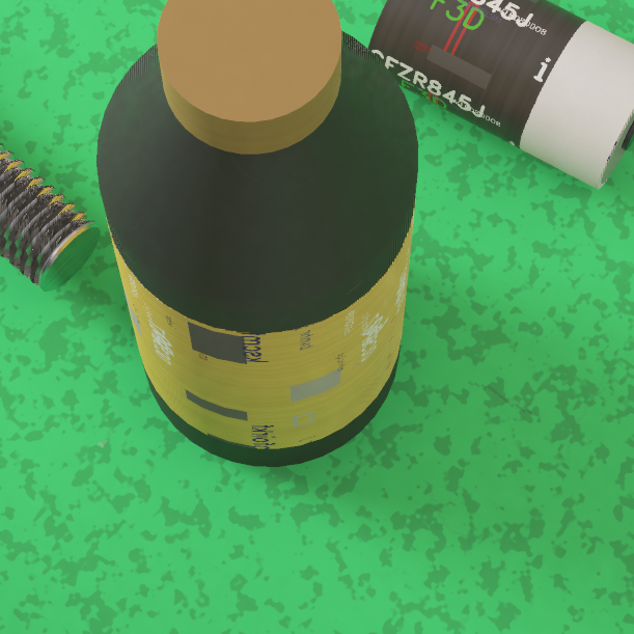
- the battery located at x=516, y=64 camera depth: 19.3 in
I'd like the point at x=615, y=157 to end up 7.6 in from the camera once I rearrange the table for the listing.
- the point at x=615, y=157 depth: 19.8 in
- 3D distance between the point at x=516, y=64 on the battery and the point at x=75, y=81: 4.2 in
